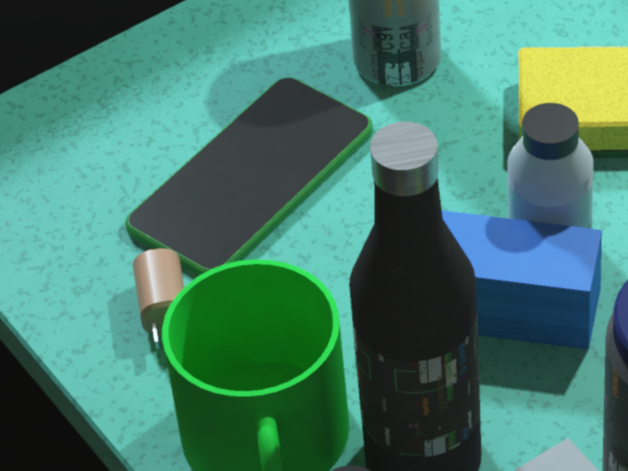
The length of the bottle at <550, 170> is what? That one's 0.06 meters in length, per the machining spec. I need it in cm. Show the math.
Real size ≈ 6.0 cm, as given
No estimate is needed, so the answer is 6.0 cm.
